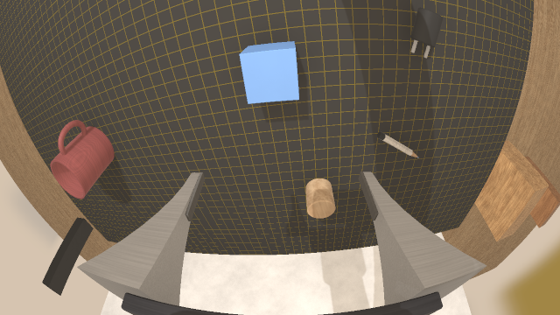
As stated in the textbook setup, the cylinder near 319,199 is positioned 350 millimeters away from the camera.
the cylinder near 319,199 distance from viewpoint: 350 millimeters.
